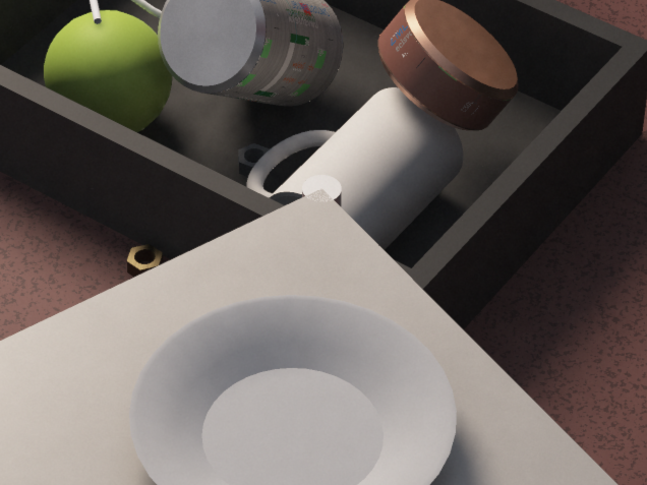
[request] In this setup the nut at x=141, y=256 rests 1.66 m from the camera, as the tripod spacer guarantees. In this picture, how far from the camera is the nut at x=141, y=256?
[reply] Using the given value, 1.66 m.
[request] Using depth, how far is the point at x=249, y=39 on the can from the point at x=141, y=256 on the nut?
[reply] It comes to 0.14 m.
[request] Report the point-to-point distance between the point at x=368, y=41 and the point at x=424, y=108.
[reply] 0.17 m
